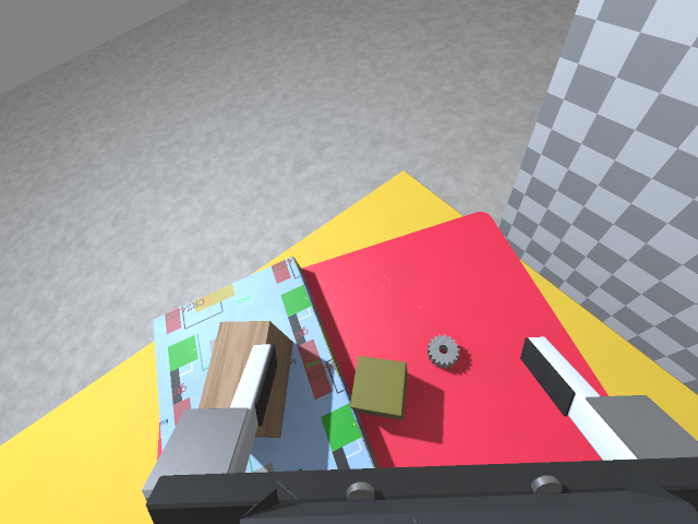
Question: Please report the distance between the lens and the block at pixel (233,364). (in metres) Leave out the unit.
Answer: 0.243

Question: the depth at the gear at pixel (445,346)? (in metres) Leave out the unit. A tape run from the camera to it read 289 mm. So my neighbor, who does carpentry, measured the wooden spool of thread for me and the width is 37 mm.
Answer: 0.289

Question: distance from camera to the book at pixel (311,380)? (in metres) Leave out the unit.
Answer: 0.281

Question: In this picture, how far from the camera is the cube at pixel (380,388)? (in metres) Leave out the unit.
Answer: 0.255

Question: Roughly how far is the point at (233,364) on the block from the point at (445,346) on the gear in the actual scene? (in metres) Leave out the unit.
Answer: 0.179

